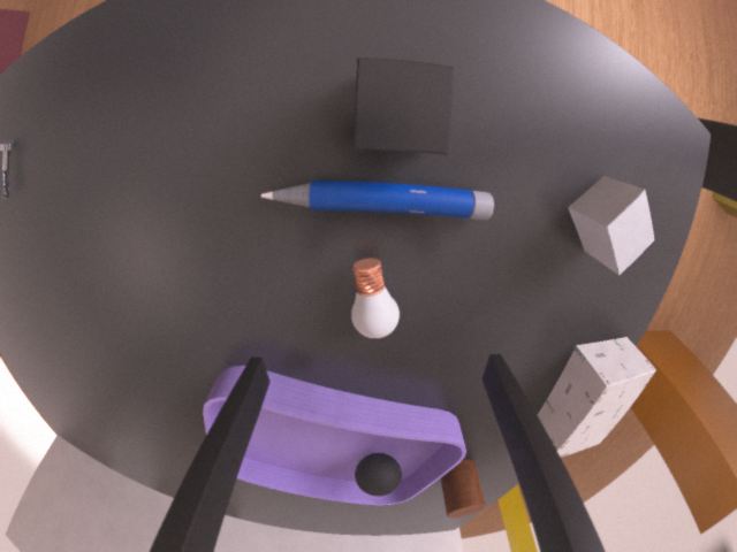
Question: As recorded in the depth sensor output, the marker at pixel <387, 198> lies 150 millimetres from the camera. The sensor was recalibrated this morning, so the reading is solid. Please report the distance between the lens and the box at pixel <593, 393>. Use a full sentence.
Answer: The z-distance from the camera to the box at pixel <593, 393> is 190 millimetres.

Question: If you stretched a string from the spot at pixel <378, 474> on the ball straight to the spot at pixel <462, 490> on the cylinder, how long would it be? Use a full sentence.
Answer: Measured point to point, the spot at pixel <378, 474> on the ball and the spot at pixel <462, 490> on the cylinder are 123 millimetres apart.

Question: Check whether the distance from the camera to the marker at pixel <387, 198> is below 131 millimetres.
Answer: no

